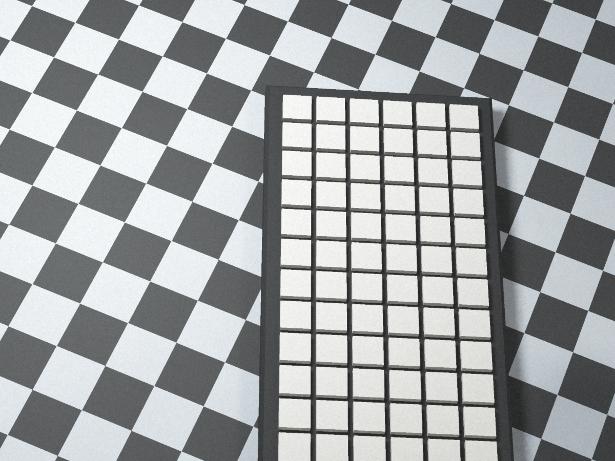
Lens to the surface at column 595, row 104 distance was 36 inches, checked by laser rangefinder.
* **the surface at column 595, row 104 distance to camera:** 36 inches
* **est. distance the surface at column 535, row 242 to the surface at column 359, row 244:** 3.6 inches
